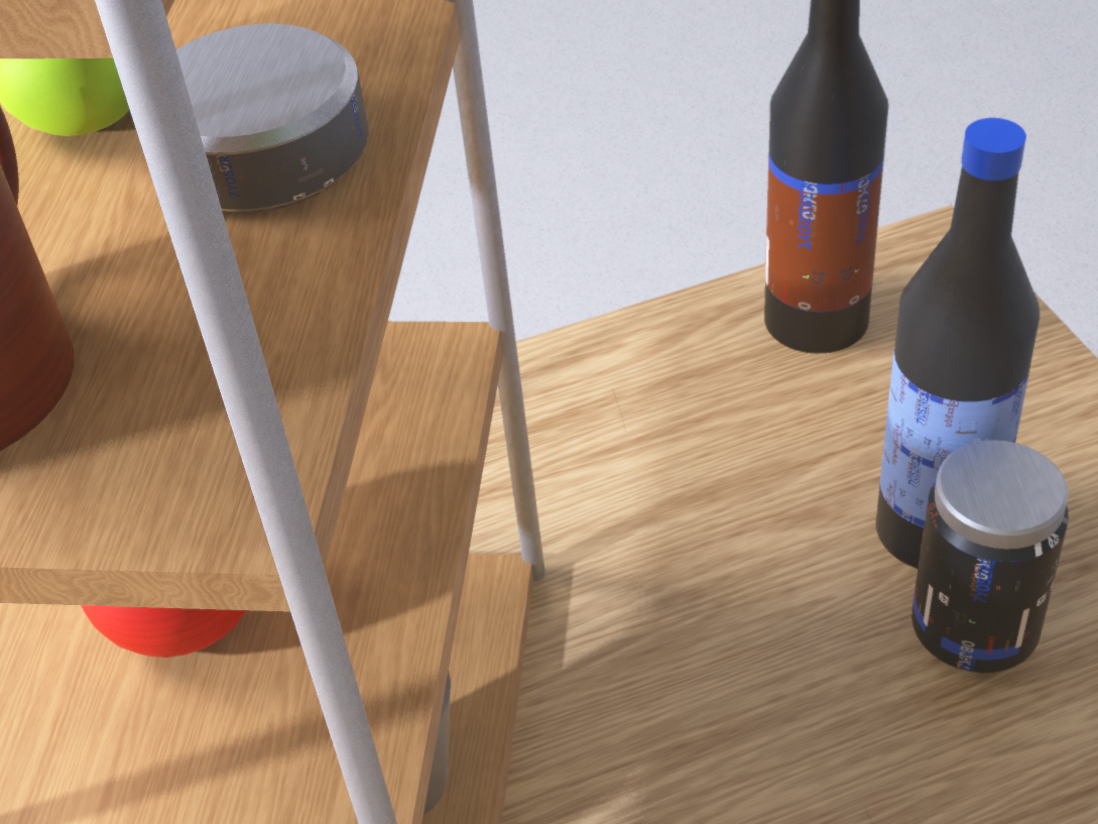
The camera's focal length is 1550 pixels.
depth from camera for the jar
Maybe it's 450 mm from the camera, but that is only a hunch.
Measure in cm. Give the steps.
Actual span ≈ 7.3 cm
Edges: (922, 540), (1055, 572)
Span in pixels = √((1055 - 922)² + (572 - 540)²) = 137 px
Depth = focal length × actual span / span in pixels = 1550 × 7.3 / 137 = 82.6 cm
